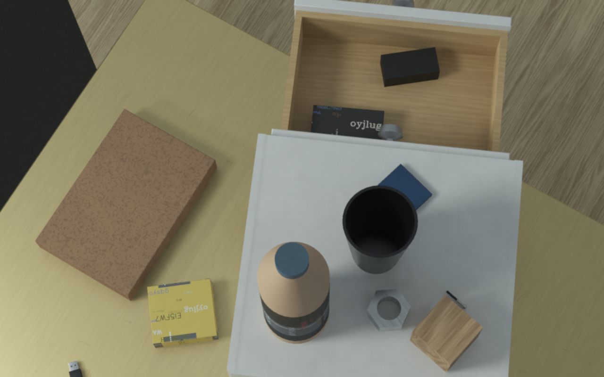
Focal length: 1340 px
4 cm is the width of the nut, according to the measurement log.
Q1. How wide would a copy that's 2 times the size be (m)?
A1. 0.08 meters

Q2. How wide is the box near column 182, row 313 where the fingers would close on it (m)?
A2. about 0.09 meters

